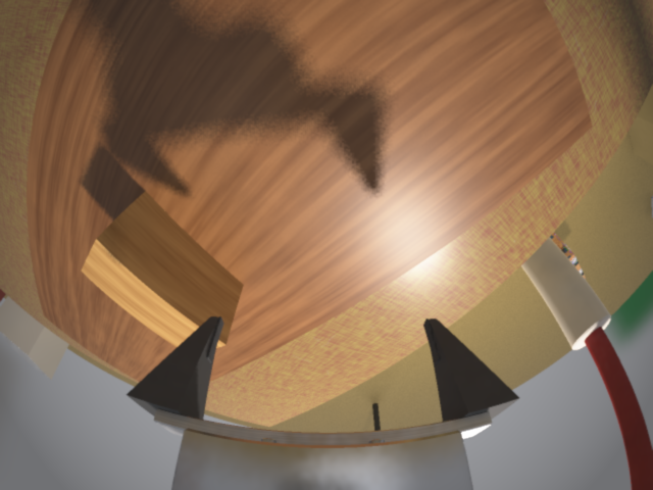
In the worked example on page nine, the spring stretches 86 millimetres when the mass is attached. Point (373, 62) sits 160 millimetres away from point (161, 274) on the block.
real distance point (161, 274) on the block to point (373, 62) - 160 millimetres.
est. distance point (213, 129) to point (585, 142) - 250 millimetres.
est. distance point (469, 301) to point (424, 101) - 176 millimetres.
